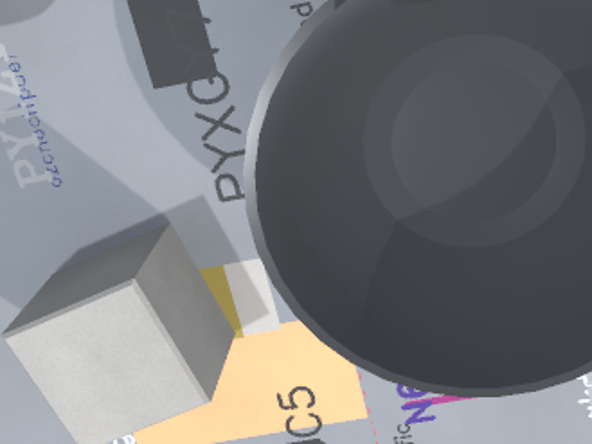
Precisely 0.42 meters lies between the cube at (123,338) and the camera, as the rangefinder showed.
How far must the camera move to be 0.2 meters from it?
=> 0.22 meters.
